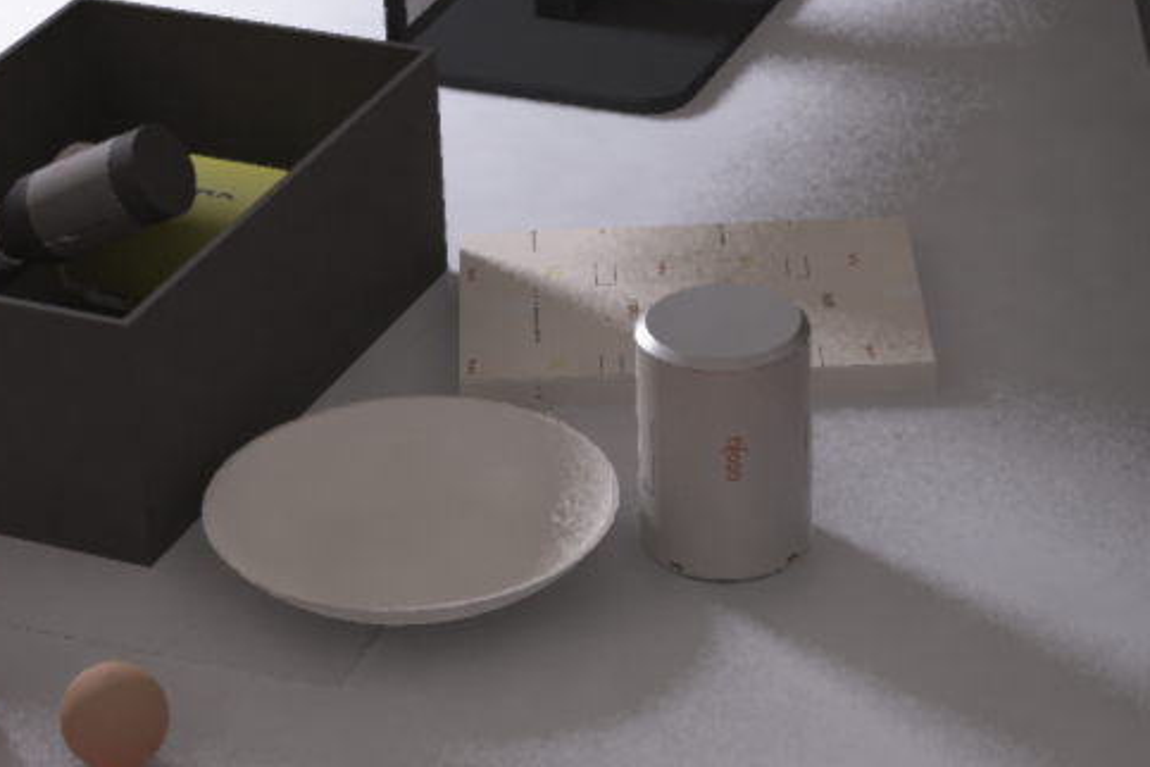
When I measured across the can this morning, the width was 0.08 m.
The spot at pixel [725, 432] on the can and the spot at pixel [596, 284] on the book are 0.3 m apart.
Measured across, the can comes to 0.08 m.
